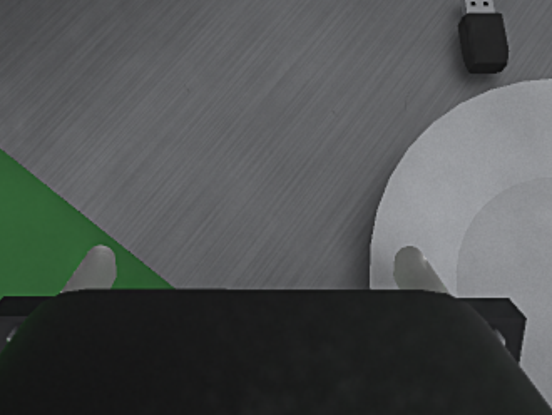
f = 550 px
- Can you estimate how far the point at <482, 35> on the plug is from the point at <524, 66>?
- approx. 24 millimetres
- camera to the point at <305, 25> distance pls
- approx. 236 millimetres
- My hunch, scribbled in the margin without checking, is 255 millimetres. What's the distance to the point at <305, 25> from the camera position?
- approx. 236 millimetres
